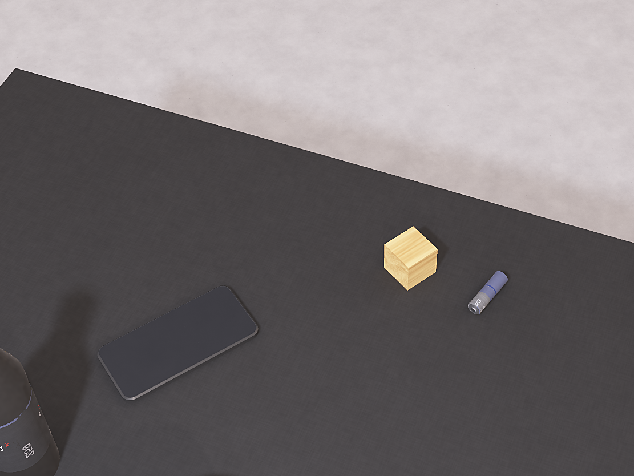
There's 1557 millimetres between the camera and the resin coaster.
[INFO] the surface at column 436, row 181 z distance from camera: 2470 millimetres
